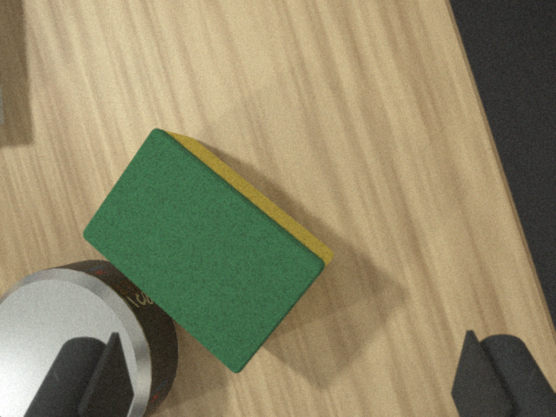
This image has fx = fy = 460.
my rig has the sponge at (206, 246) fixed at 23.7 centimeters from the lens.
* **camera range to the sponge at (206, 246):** 23.7 centimeters
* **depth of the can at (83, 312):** 25.7 centimeters
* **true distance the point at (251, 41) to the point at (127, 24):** 8.4 centimeters
